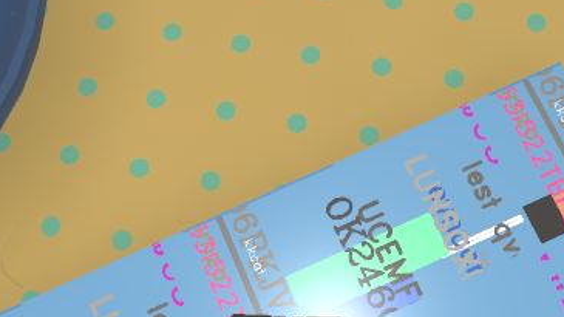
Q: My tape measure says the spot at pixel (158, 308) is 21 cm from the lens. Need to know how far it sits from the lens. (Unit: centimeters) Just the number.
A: 21
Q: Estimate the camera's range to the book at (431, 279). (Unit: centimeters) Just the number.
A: 20.6
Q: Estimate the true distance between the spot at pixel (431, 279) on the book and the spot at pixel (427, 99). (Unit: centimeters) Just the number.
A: 6.3
